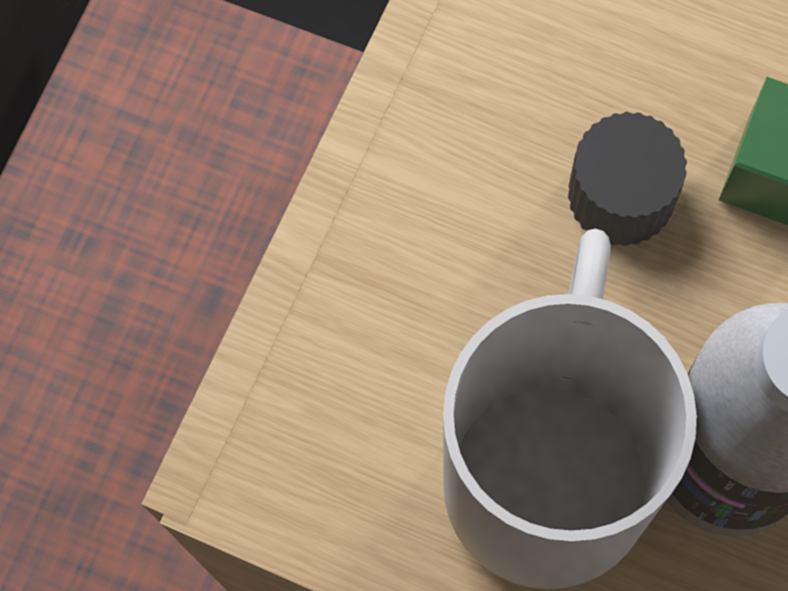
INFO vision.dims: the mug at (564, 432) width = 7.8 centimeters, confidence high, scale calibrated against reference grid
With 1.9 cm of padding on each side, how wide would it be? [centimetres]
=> 11.6 cm
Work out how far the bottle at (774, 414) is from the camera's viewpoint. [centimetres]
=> roughly 48.5 cm
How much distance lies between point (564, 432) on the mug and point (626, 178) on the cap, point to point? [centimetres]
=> roughly 9.7 cm
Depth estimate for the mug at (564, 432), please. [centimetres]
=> roughly 60.8 cm
